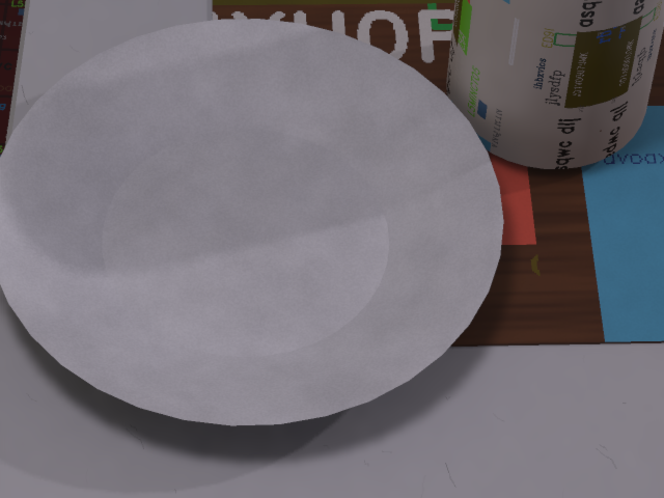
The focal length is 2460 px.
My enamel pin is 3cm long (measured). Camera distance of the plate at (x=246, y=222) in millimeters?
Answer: approximately 853 mm
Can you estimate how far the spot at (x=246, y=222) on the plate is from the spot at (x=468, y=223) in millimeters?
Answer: approximately 77 mm
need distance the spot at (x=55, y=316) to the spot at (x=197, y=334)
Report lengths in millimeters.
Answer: approximately 48 mm
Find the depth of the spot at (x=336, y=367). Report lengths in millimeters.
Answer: approximately 808 mm
